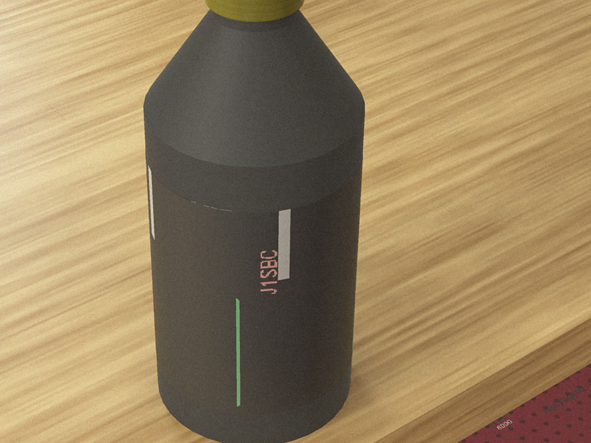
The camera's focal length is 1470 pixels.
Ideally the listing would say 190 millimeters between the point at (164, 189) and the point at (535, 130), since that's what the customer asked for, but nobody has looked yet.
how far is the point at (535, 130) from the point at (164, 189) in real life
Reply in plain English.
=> The point at (164, 189) and the point at (535, 130) are 259 millimeters apart.
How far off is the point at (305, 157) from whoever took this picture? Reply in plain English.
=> The point at (305, 157) has a depth from the camera of 436 millimeters.
